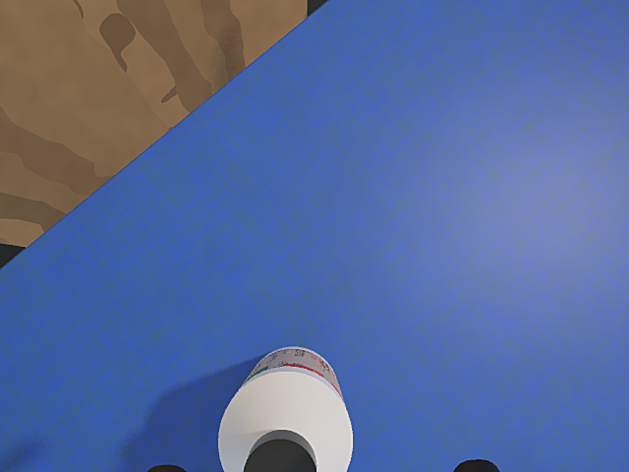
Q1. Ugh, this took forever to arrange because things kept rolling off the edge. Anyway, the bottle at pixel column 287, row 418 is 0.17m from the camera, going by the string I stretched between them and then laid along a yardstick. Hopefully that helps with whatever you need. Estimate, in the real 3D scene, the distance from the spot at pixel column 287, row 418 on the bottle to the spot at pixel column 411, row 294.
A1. 0.13m.

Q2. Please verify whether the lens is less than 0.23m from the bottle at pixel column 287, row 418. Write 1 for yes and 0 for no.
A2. 1

